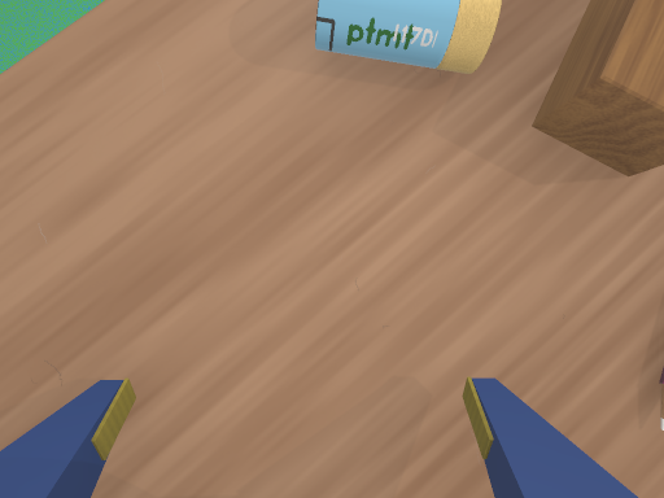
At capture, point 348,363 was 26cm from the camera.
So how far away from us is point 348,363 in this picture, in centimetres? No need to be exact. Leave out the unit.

26

